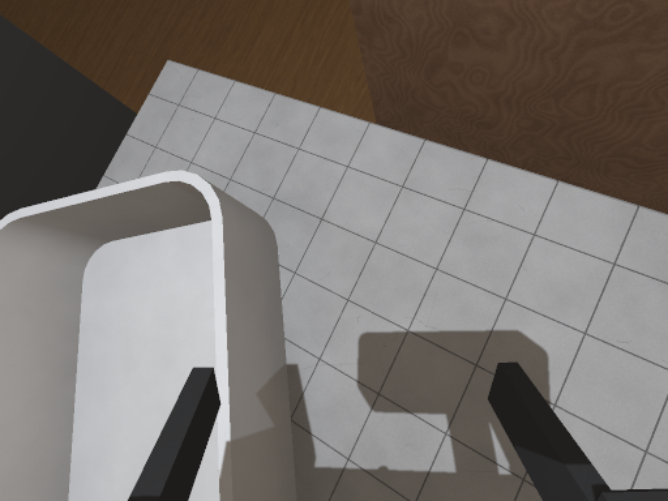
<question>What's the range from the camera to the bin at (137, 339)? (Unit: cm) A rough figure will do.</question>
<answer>22</answer>
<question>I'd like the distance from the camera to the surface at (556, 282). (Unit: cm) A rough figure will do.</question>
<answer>17</answer>
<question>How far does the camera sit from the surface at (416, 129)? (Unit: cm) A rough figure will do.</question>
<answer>74</answer>
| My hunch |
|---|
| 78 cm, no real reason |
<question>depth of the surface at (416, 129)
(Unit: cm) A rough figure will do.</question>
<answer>74</answer>
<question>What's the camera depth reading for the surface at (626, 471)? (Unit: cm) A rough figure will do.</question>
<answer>15</answer>
